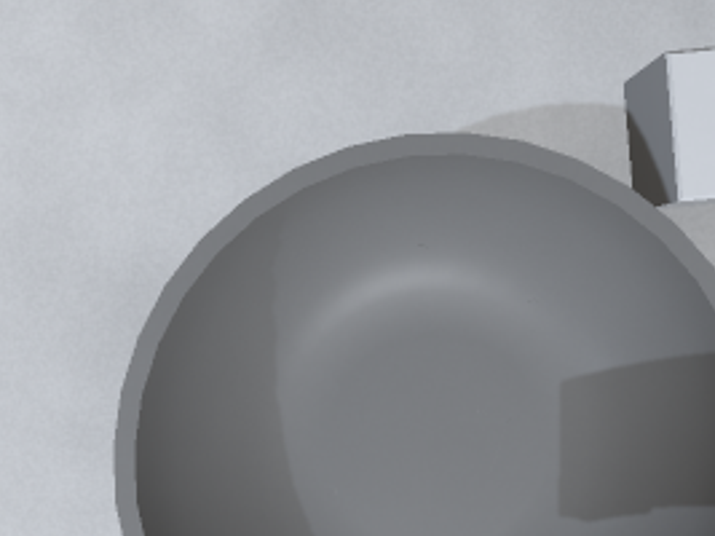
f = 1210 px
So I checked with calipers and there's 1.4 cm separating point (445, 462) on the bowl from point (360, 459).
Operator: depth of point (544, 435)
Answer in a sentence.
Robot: It's 19.6 cm away.
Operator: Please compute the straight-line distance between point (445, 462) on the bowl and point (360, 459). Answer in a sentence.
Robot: It comes to 1.4 cm.
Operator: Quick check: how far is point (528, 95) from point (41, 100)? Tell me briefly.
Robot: Straight line: 8 cm.
